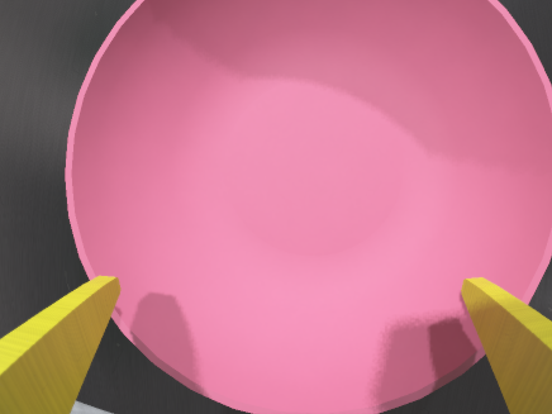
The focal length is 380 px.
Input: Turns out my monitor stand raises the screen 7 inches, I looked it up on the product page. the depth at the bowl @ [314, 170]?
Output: Its depth is about 6 inches.
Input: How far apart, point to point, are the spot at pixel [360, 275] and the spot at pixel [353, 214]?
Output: They're about 1 inch apart.
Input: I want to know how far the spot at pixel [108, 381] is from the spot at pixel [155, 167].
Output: 4 inches
